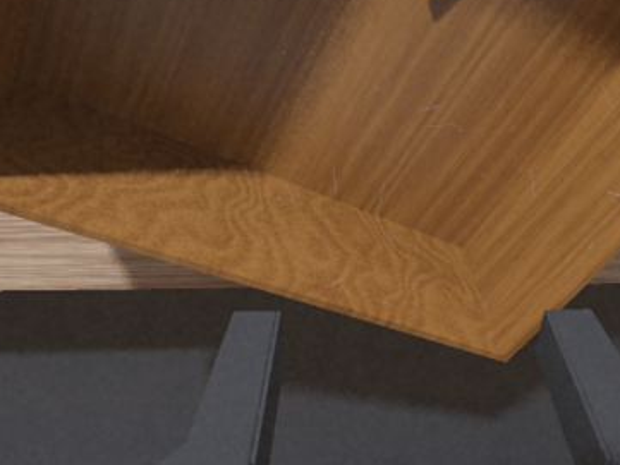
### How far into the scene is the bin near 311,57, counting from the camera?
23.1 cm

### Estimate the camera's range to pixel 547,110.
25.1 cm

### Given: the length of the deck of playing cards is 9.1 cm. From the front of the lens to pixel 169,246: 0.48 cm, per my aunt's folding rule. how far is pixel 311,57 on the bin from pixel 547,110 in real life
11.7 cm

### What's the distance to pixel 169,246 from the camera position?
0.48 cm can't be right. It looks like about 20.3 cm.

